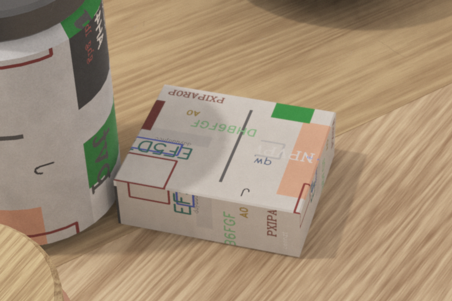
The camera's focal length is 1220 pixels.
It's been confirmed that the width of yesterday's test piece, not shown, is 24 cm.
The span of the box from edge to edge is 9 cm.
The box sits 57 cm from the camera.
